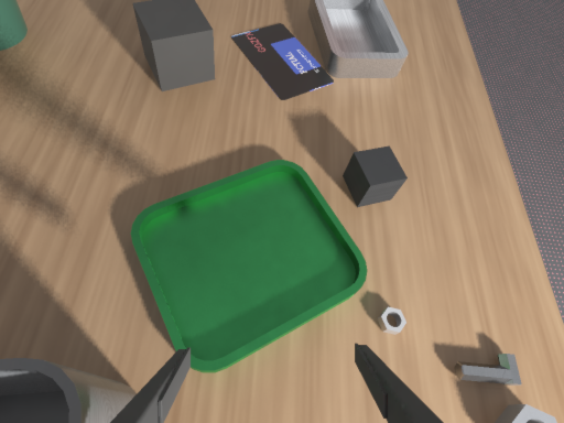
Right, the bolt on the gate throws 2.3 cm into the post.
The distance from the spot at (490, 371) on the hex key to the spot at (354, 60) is 23.9 cm.
